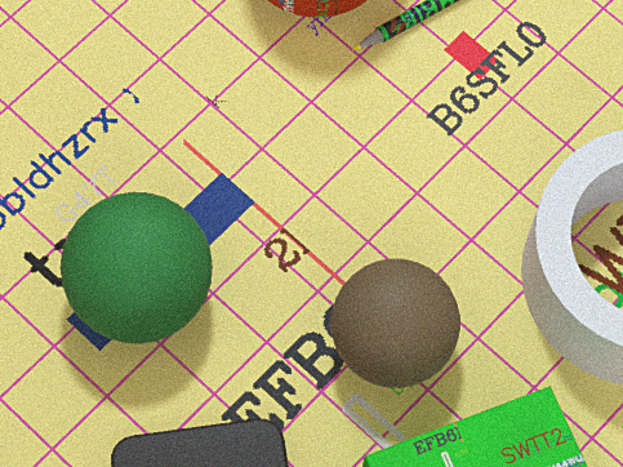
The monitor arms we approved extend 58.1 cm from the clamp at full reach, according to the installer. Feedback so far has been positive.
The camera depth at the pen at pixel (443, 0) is 92.5 cm.
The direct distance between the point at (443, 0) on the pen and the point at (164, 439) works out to 25.4 cm.
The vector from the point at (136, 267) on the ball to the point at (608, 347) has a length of 20.6 cm.
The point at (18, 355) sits 86 cm from the camera.
